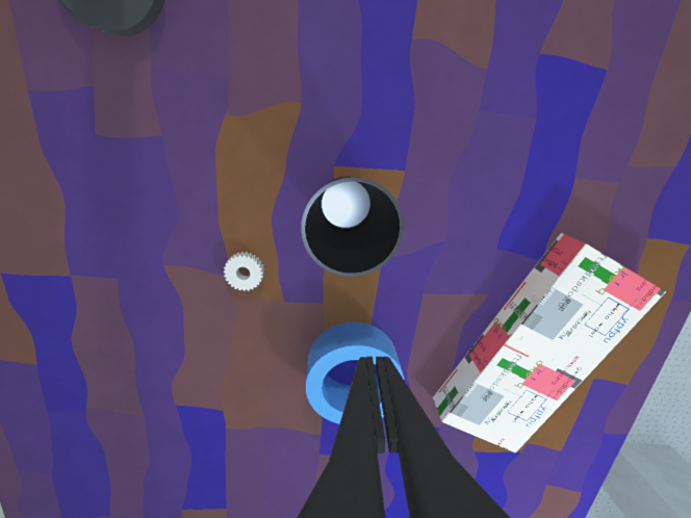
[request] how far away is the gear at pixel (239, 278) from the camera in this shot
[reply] Approximately 14.9 inches.
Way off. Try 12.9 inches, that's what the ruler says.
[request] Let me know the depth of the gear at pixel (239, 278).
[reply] You said it's 12.9 inches.
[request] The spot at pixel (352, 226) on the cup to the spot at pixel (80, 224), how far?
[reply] Straight line: 9.8 inches.
